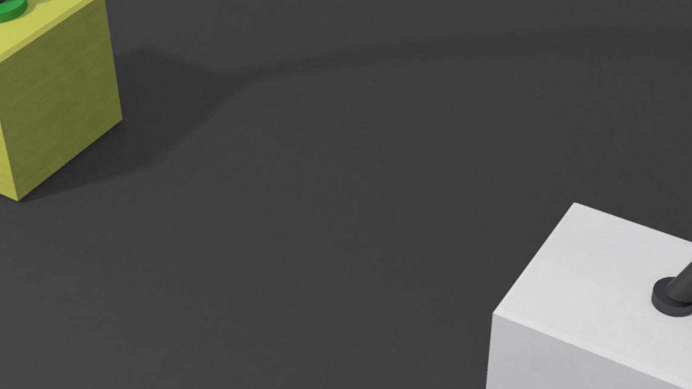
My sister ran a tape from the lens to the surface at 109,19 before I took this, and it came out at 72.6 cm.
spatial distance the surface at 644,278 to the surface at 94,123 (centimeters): 29.2
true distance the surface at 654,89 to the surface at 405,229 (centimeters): 17.8
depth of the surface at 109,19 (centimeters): 72.6
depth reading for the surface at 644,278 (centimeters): 47.2
